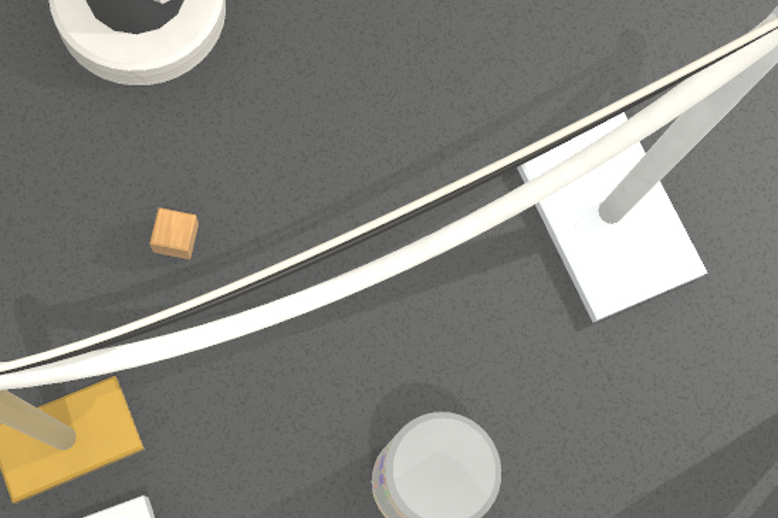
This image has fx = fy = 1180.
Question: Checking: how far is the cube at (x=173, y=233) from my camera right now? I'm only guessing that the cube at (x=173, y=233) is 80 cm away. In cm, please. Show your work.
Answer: Real span ≈ 2.8 cm
Edges: (154, 228), (194, 238)
Apparent span = √((194 - 154)² + (238 - 228)²) = 41 px
Depth = focal length × real span / apparent span = 1180 × 2.8 / 41 = 80.6 cm
